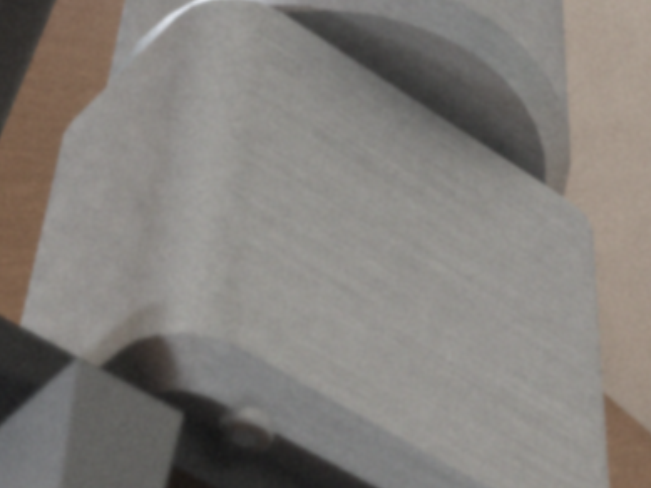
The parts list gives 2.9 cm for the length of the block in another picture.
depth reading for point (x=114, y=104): 21.1 cm
